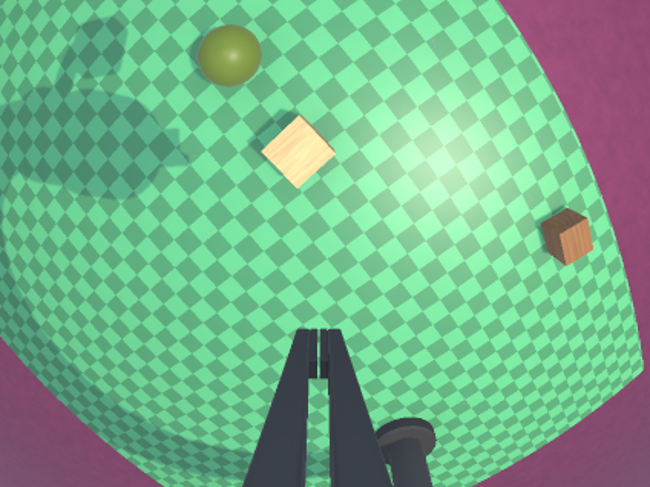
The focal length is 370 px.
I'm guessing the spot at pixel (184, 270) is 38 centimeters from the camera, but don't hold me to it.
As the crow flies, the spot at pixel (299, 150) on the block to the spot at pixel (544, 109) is 26 centimeters.
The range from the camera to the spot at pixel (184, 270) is 39 centimeters.
